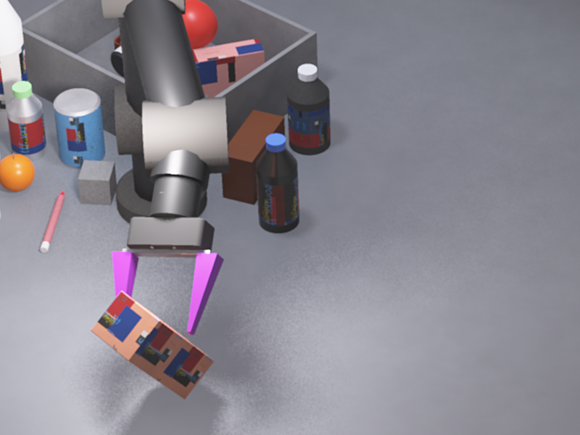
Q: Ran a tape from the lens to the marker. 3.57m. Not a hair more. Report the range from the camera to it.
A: 3.57m
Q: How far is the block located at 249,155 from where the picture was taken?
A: Roughly 3.58m
